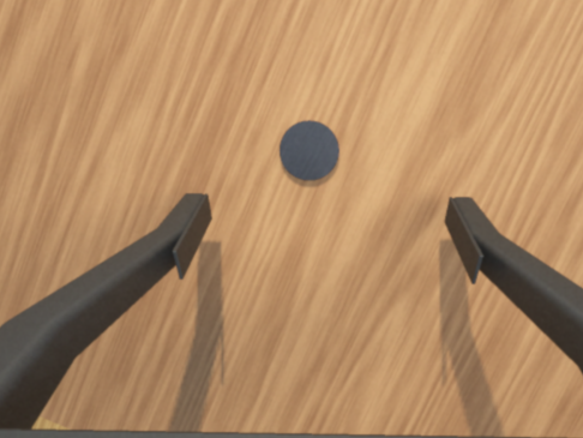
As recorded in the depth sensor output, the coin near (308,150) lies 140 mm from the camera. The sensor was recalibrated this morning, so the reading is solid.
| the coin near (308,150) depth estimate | 140 mm |
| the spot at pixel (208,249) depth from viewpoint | 154 mm |
